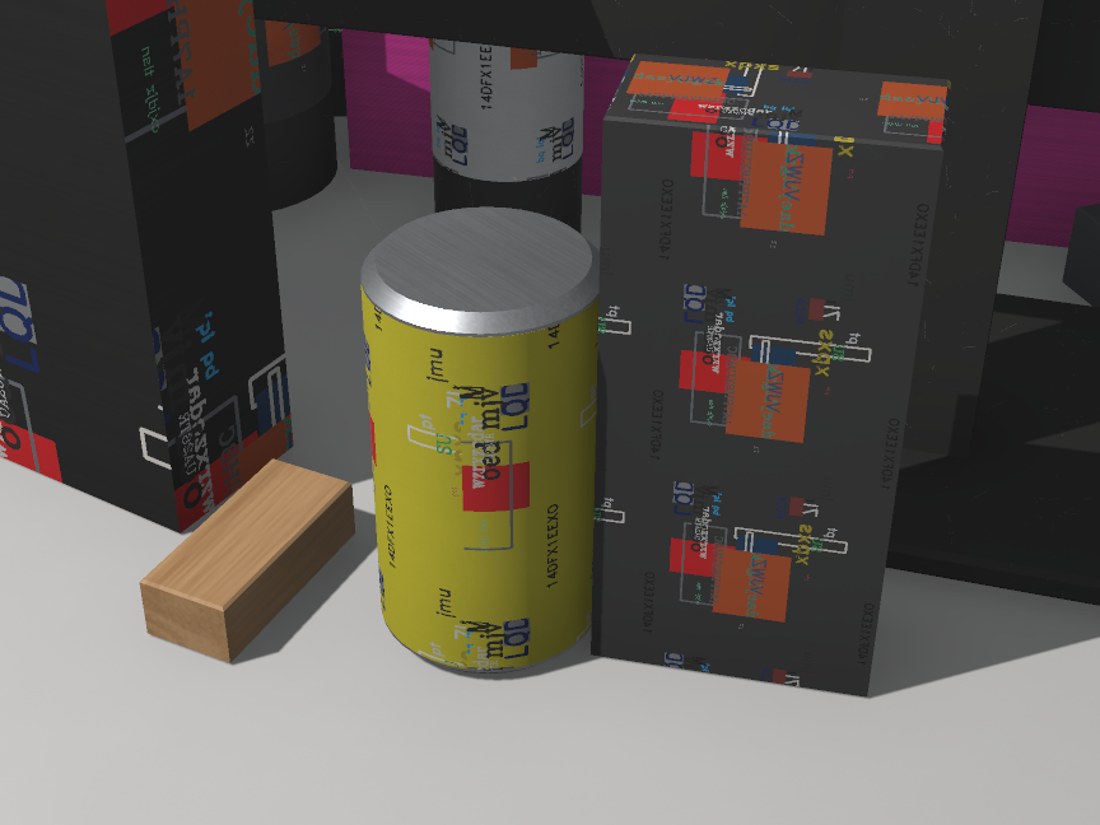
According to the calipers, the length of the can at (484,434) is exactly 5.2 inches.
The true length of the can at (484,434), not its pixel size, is 5.2 inches.
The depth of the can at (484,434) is 18.8 inches.
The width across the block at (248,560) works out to 1.4 inches.
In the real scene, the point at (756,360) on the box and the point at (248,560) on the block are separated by 6.6 inches, point to point.
